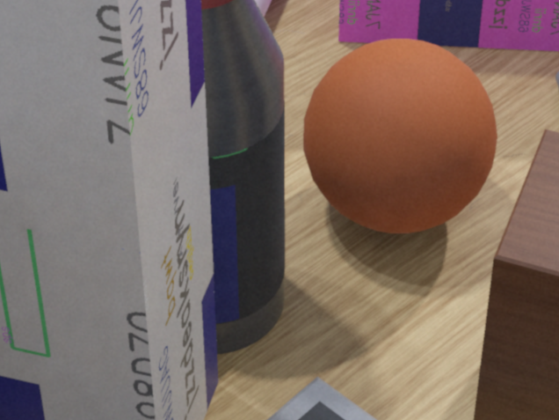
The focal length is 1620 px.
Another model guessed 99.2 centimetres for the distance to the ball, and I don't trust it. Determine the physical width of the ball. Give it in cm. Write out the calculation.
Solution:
Distance from the camera ≈ 54.3 cm
Endpoints: (303, 136), (497, 136)
Span in the image = 497 − 303 = 194 px
Real span = distance from the camera × span in the image / focal length = 54.3 × 194 / 1620 = 6.5 cm
